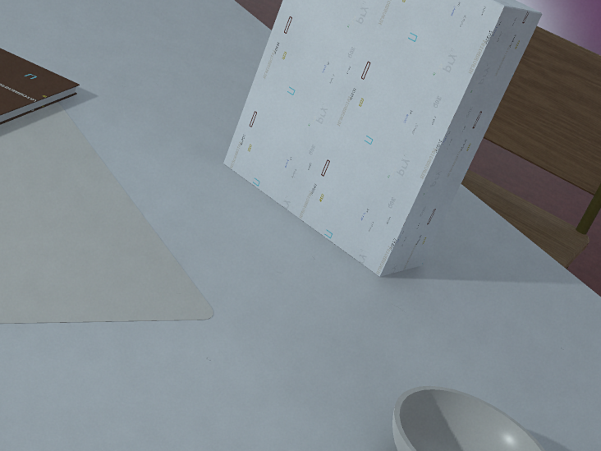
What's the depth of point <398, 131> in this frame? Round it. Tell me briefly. 65 centimetres or so.
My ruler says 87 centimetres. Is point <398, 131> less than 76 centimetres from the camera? nope
